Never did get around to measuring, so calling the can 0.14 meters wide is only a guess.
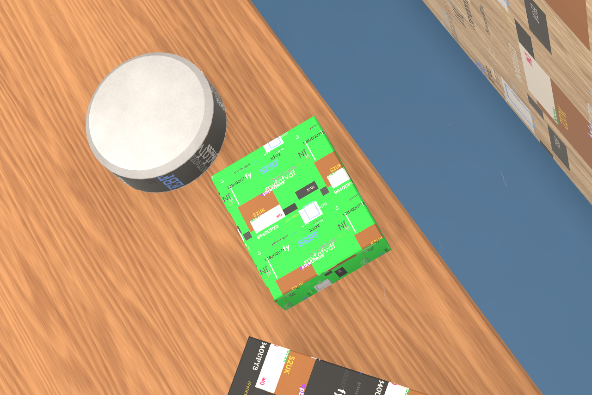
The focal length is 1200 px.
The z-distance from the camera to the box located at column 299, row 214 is 0.702 meters.
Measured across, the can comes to 0.088 meters.
